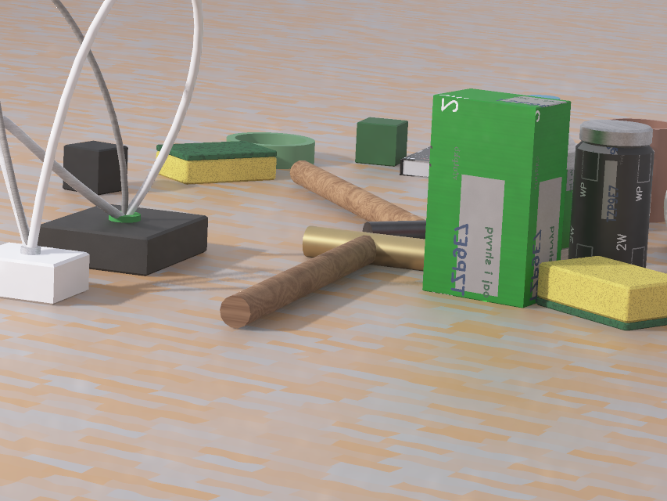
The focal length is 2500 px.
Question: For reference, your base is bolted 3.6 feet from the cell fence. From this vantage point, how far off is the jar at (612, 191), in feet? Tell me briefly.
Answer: The distance between the lens and the jar at (612, 191) is 6.7 feet.

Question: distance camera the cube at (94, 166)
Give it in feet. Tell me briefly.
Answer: The cube at (94, 166) has a depth from the camera of 7.8 feet.

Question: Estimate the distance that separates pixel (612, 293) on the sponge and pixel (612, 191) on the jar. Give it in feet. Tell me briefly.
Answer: Going straight from pixel (612, 293) on the sponge to pixel (612, 191) on the jar covers 0.5 feet.

